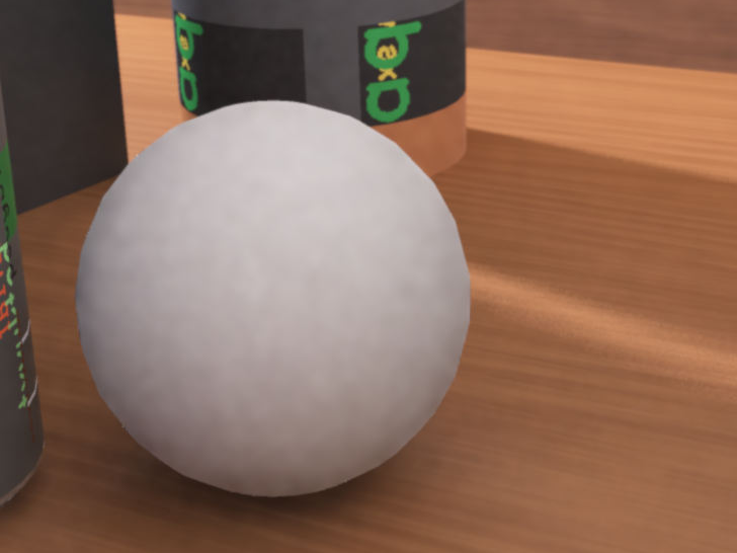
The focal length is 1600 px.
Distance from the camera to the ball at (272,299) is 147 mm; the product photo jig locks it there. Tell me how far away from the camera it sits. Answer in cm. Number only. 14.7
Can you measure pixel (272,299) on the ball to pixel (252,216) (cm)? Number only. 0.8
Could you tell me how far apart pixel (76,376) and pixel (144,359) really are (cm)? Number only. 5.1
